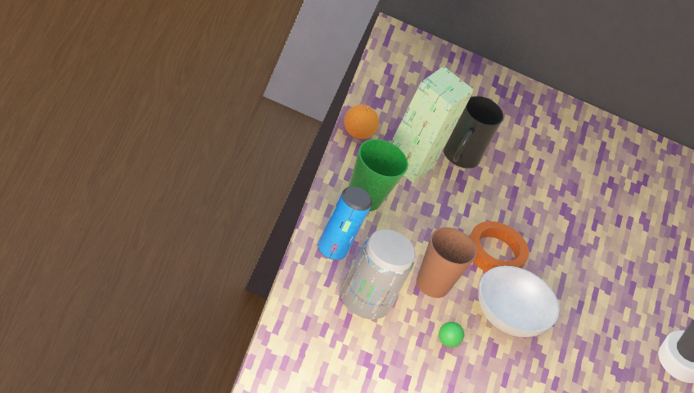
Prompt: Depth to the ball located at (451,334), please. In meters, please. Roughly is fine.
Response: 4 metres

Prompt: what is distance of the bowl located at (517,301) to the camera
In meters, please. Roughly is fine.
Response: 4.2 metres

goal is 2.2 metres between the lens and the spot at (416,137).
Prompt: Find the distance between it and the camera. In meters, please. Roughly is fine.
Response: 4.2 metres

